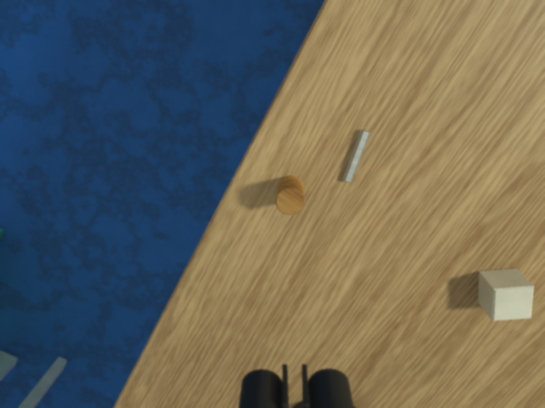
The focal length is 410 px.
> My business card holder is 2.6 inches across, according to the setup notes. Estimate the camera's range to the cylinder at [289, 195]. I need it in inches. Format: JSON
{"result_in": 12.7}
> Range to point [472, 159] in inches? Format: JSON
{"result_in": 13.3}
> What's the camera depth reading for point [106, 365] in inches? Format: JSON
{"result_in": 57.6}
